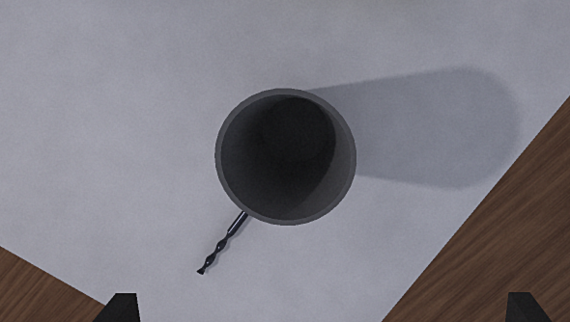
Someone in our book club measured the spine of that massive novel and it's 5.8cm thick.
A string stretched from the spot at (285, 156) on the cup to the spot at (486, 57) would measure 14cm.
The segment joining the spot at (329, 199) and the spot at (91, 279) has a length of 21cm.
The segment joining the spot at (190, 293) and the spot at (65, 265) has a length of 9cm.
